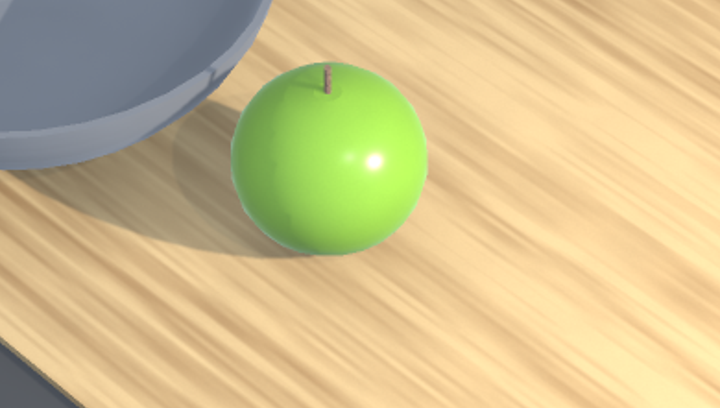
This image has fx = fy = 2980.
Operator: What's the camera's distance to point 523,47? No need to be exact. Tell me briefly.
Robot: Point 523,47 sits 105cm from the camera.
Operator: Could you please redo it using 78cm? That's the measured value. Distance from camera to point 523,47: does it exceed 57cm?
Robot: Yep.
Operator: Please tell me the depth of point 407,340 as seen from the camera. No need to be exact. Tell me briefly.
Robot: The camera is separated from point 407,340 by 70cm.
